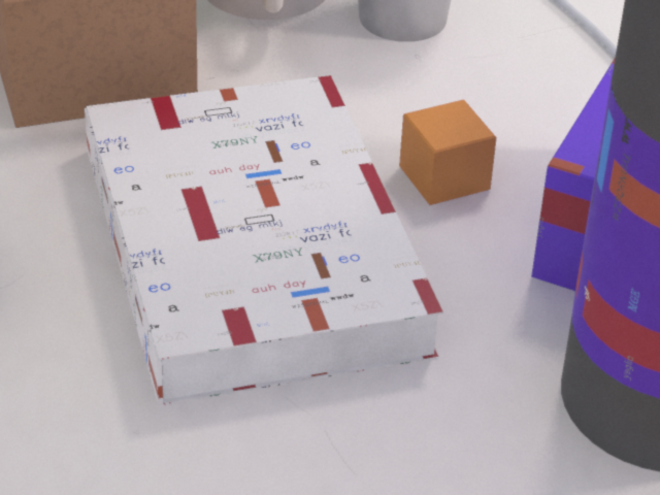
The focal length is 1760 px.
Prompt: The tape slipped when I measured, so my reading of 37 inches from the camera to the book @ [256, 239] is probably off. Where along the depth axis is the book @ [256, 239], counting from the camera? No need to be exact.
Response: 30 inches

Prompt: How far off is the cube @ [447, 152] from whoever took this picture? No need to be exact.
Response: 32 inches

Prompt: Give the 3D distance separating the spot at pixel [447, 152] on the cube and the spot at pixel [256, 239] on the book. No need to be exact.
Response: 4 inches

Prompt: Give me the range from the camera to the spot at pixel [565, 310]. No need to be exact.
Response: 31 inches

